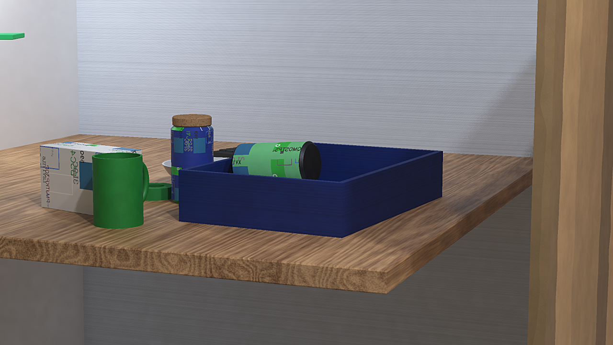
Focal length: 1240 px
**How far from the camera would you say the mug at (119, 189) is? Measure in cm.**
172 centimeters

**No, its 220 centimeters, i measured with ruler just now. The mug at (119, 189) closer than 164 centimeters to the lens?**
No

